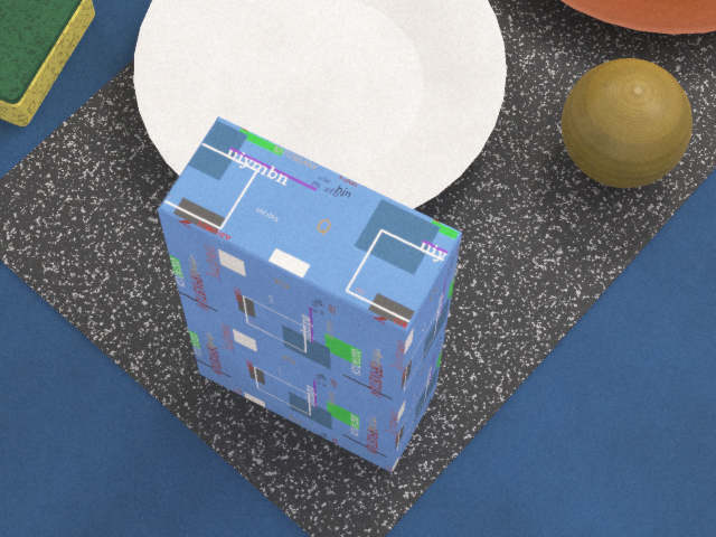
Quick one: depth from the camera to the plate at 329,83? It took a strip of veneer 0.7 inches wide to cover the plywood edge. approximately 27.7 inches
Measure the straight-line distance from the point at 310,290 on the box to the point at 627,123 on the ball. approximately 8.1 inches
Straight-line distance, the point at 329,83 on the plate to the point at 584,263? approximately 5.7 inches
